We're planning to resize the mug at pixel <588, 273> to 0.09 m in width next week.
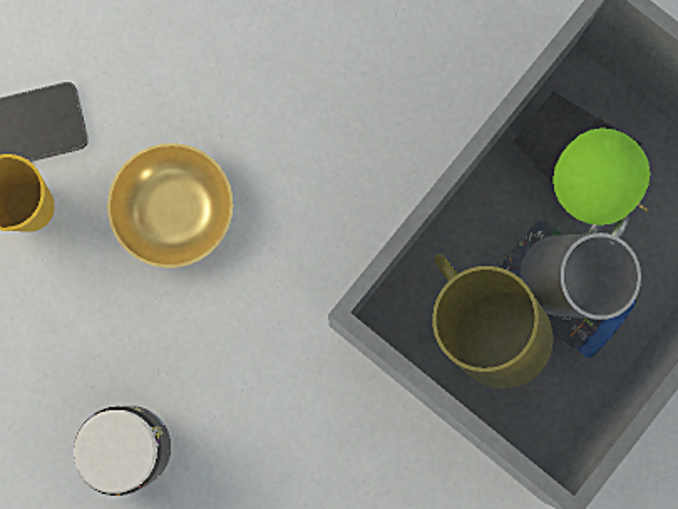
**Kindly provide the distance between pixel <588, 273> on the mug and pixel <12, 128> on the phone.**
0.57 m

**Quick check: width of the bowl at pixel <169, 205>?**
0.12 m

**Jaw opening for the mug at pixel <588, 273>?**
0.1 m

